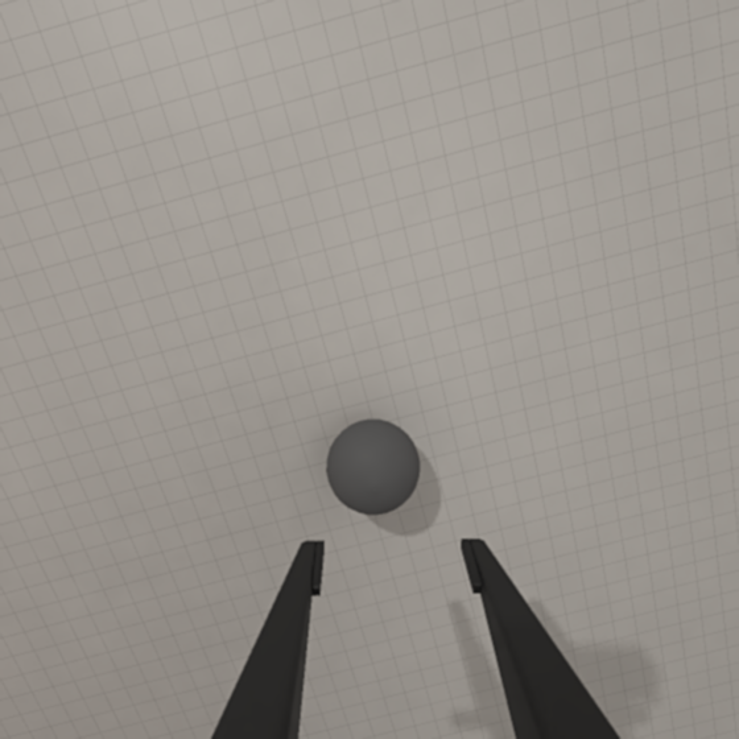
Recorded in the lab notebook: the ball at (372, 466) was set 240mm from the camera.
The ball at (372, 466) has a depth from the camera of 240mm.
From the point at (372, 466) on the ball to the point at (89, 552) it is 214mm.
